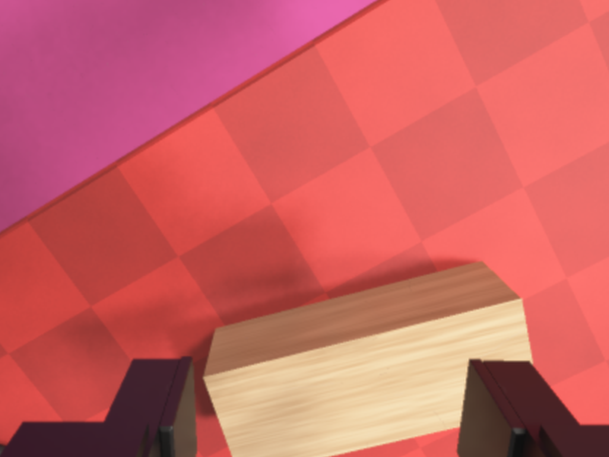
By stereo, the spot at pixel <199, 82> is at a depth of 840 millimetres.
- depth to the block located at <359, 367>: 151 millimetres
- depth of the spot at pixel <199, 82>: 840 millimetres
